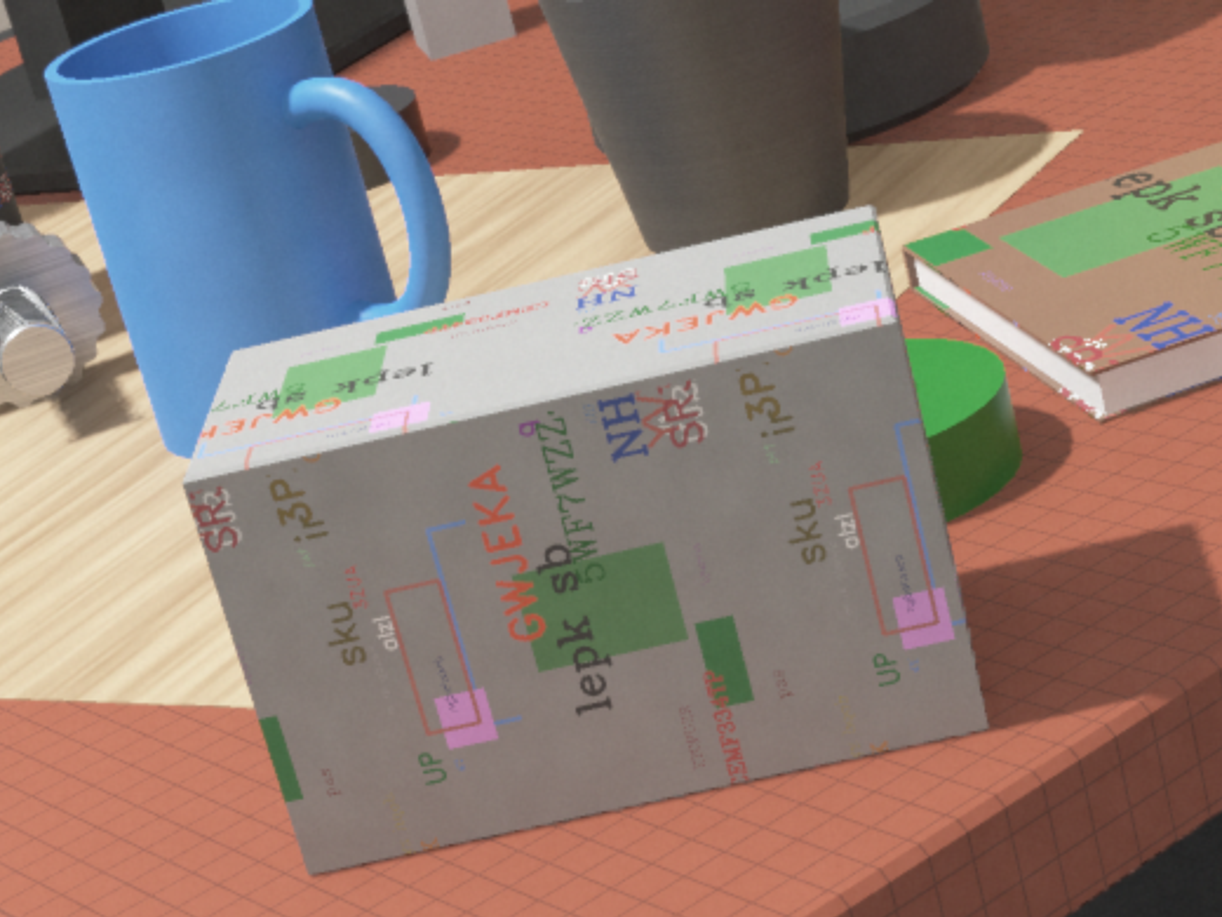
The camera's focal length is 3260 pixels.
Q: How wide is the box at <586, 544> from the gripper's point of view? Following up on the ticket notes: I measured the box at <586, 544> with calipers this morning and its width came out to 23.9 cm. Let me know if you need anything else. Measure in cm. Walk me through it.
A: Physical span = 23.9 cm (given)
Answer: 23.9 cm
